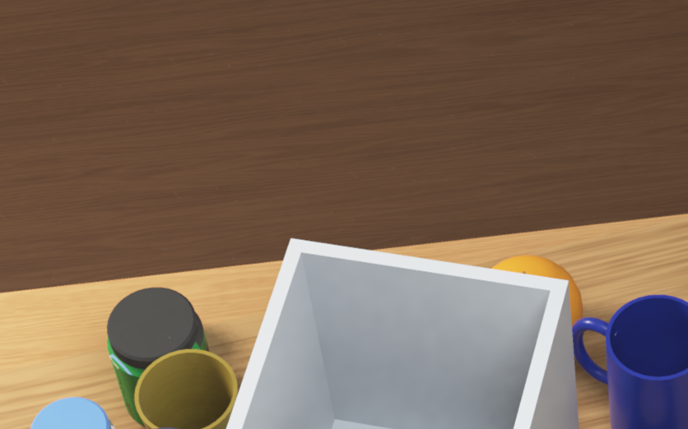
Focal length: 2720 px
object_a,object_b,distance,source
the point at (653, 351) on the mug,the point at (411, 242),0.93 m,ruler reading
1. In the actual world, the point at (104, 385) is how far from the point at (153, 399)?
I get 0.1 m.
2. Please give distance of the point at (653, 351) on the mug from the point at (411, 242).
I get 0.93 m.
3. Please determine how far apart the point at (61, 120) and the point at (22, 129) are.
I get 0.04 m.
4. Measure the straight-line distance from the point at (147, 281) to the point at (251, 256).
I get 0.82 m.
